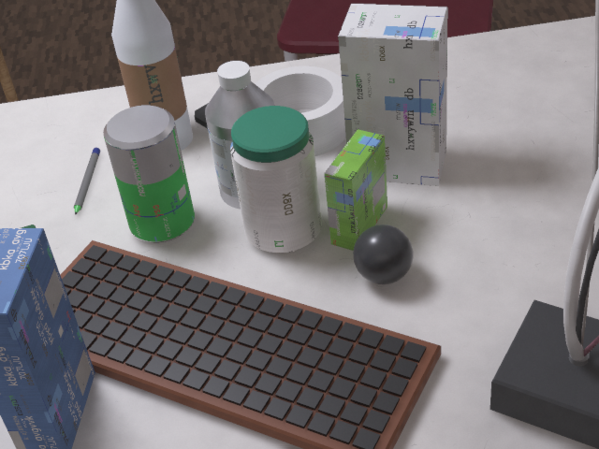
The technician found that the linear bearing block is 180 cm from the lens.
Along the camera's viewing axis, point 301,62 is 118 cm out.
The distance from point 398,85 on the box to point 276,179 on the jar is 15 cm.
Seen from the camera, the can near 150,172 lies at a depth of 89 cm.
